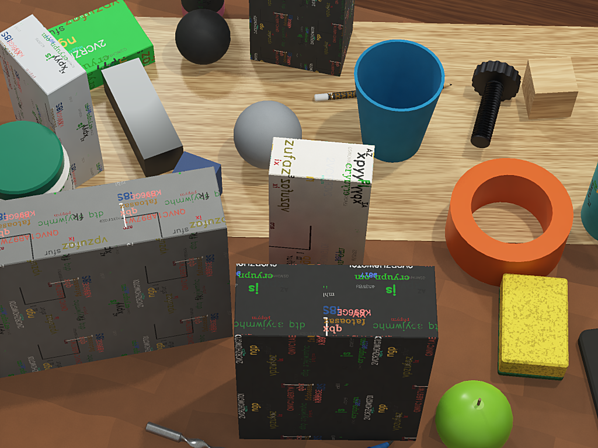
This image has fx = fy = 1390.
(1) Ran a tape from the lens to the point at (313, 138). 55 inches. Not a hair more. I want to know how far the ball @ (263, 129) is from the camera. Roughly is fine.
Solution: Roughly 52 inches.
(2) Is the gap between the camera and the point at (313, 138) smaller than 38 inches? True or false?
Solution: False.
